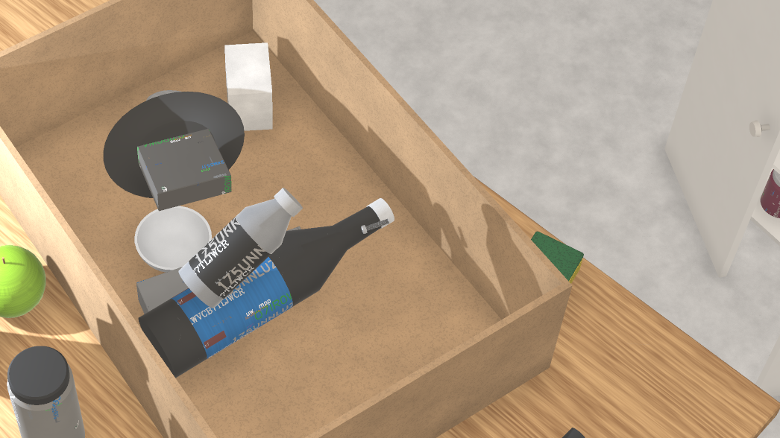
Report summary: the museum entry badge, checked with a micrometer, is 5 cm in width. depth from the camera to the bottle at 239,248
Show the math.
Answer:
True size ≈ 5.3 cm
Edges: (225, 225), (261, 263)
Size in the image = √((261 - 225)² + (263 - 225)²) = 52 px
Focal length ≈ 1580 px
Depth = focal length · true size / size in the image = 1580 · 5.3 / 52 = 161.0 cm
